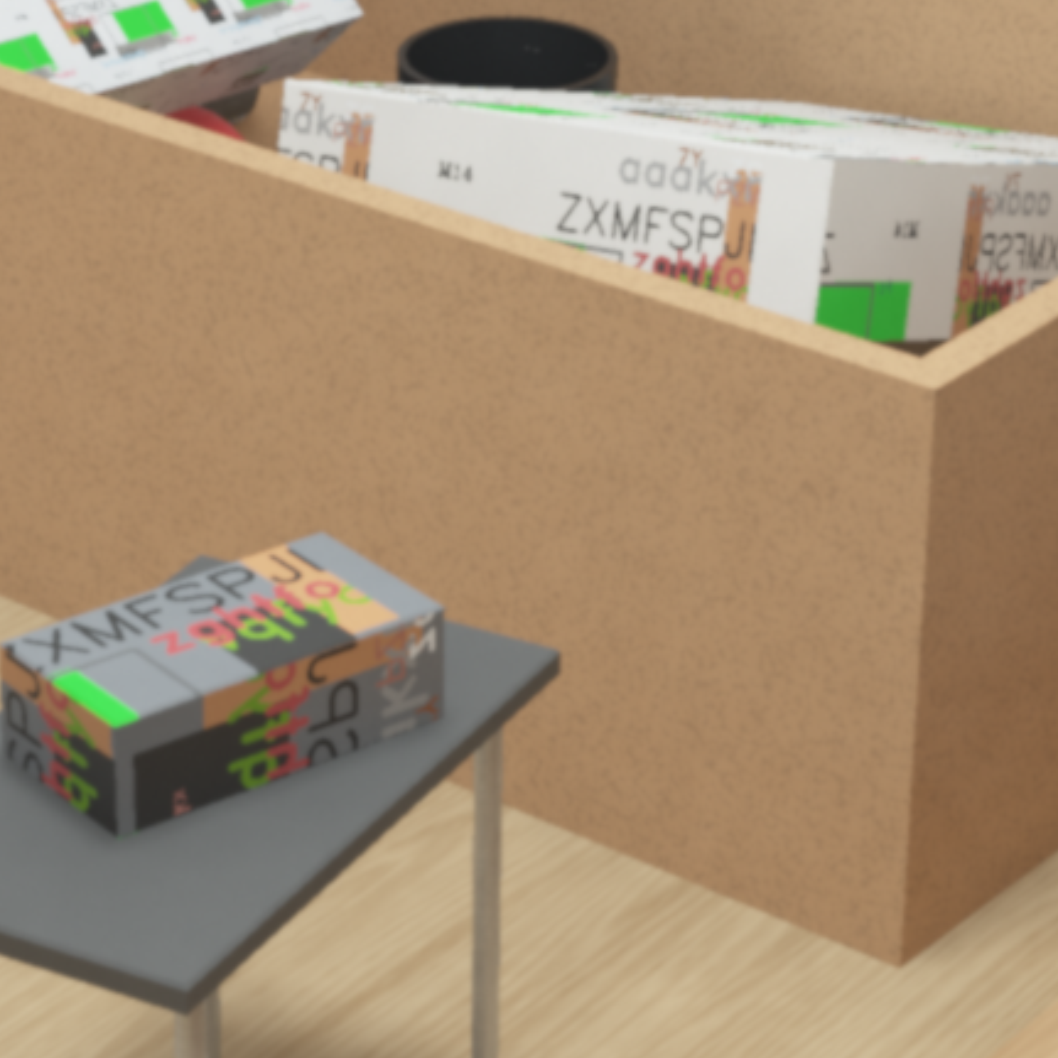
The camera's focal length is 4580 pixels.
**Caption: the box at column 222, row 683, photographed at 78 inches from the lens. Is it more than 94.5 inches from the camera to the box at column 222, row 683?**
No.

